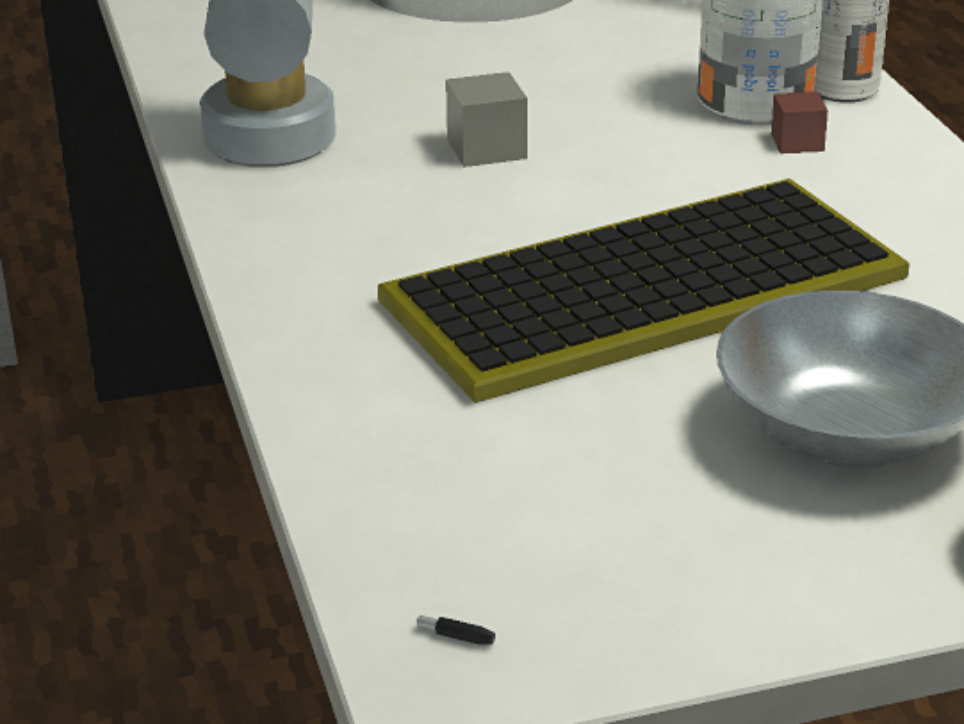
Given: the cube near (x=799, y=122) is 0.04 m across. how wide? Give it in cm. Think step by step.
Actual size = 4.0 cm, as given
There's nothing to calculate: the width is 4.0 cm.
